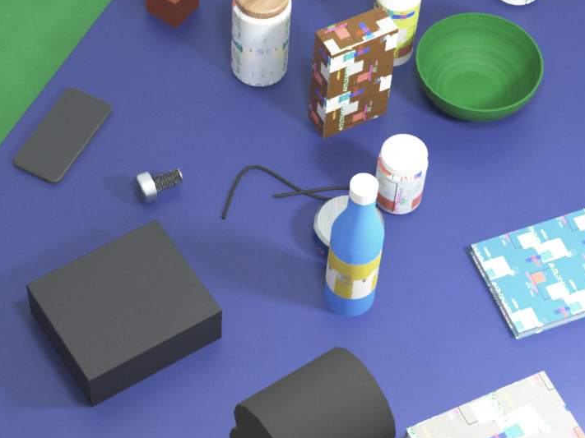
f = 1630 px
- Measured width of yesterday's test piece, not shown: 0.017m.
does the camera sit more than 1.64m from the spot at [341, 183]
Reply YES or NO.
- YES
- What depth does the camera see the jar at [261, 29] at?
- Around 2.03m.
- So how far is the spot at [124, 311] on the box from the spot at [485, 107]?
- Roughly 0.57m in a straight line.
